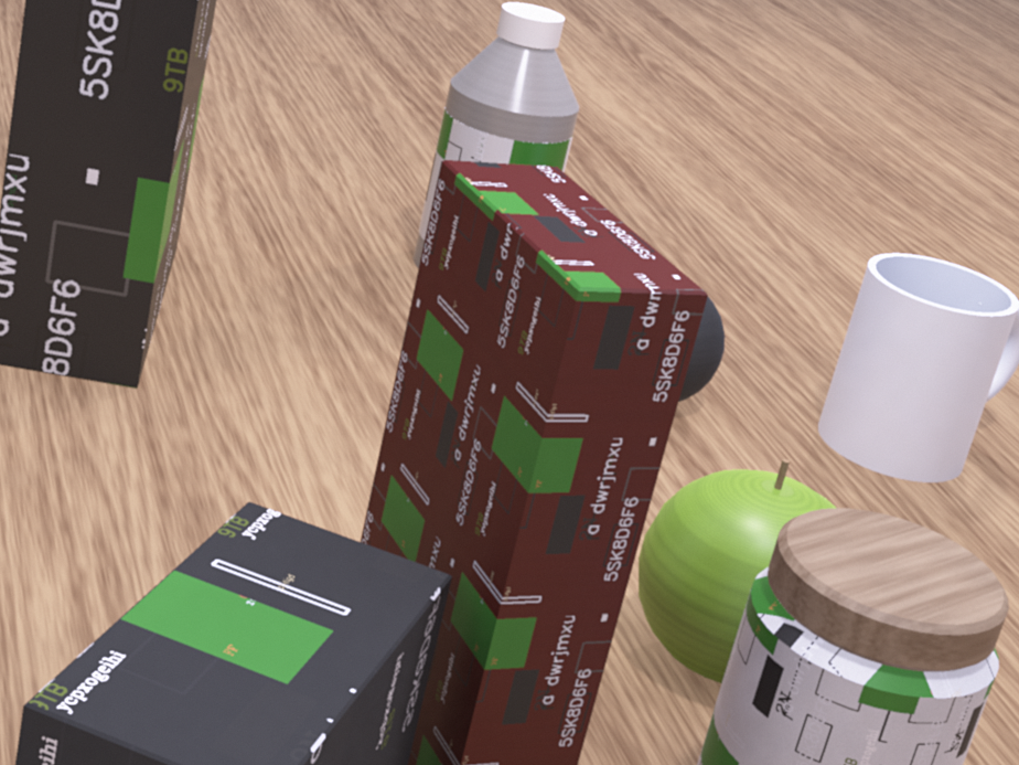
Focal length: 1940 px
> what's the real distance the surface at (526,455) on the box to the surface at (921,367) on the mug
About 0.364 metres.
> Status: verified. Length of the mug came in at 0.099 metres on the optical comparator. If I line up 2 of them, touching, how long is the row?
0.198 metres.
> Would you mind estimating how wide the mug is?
About 0.067 metres.
